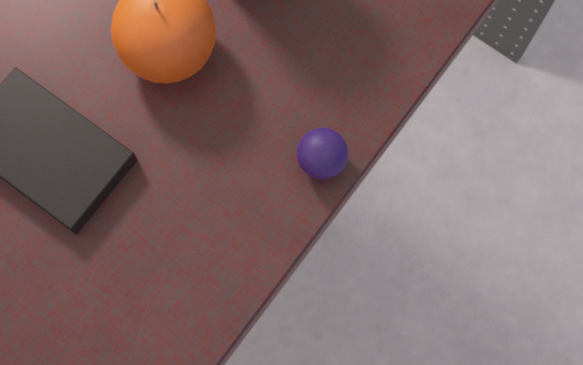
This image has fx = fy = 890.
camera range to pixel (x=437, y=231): 148.1 cm
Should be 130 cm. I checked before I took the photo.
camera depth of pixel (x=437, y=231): 130 cm
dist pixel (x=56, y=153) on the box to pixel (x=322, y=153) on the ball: 18 cm
